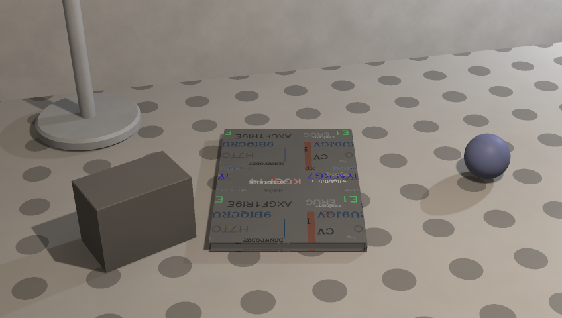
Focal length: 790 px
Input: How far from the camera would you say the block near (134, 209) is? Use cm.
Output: 62.6 centimeters.
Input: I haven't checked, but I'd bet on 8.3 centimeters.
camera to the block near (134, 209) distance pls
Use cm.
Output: 62.6 centimeters.
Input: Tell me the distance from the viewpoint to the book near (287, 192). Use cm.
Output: 71.8 centimeters.
